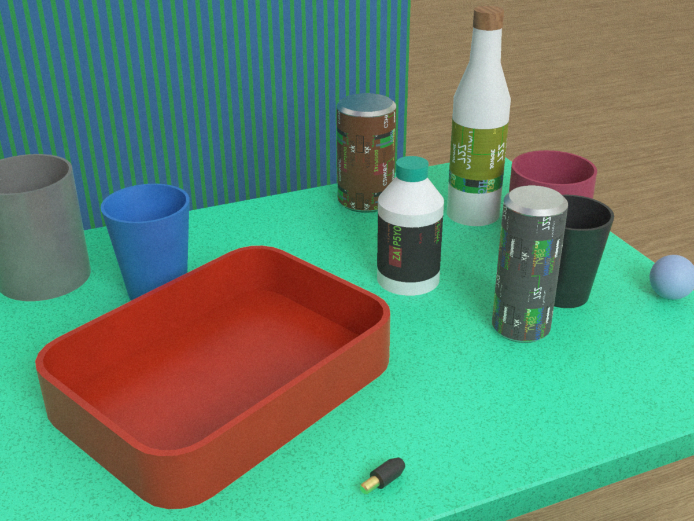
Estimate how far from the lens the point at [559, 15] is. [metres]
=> Roughly 4.283 m
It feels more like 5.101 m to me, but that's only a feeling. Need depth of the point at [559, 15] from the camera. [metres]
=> Roughly 4.283 m
